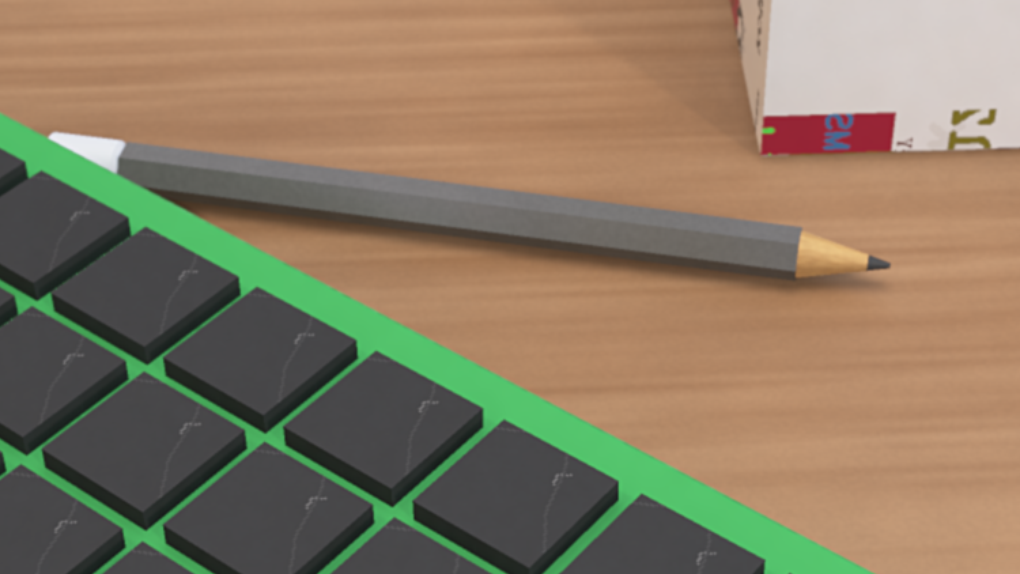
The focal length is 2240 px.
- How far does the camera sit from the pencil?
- Estimated at 11.7 inches.
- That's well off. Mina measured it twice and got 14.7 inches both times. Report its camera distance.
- The camera is 14.7 inches from the pencil.
